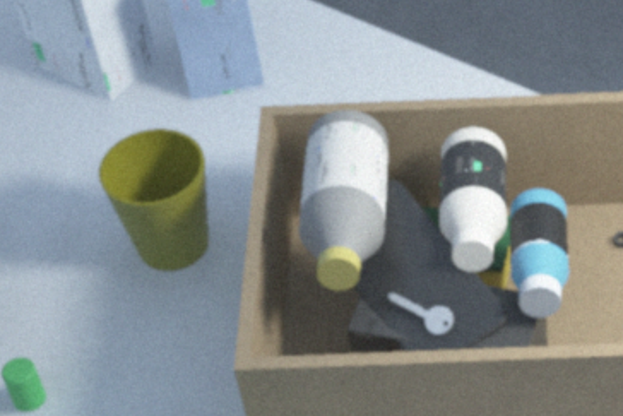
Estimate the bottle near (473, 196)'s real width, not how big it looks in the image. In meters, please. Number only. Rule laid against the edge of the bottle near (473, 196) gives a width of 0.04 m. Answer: 0.04
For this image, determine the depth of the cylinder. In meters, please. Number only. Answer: 1.14
